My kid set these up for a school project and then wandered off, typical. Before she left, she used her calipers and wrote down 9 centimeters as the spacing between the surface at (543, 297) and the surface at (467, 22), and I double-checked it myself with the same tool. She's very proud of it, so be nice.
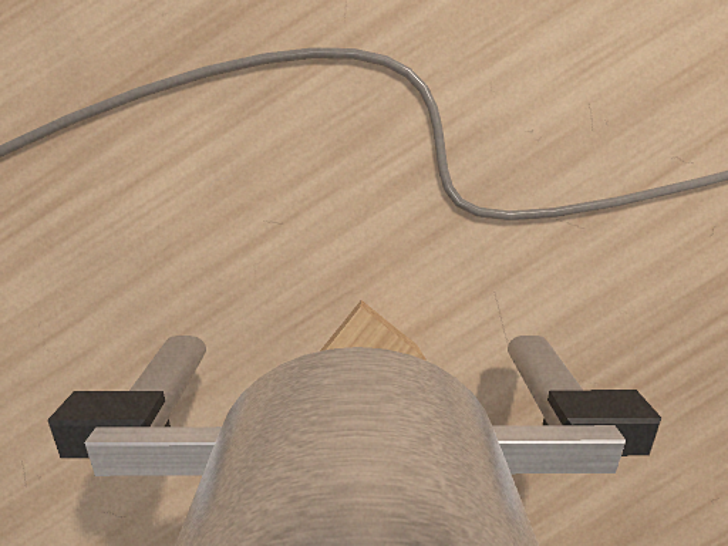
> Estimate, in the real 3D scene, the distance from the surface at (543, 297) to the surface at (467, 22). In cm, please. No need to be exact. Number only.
9
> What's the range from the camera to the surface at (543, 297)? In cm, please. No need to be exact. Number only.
14
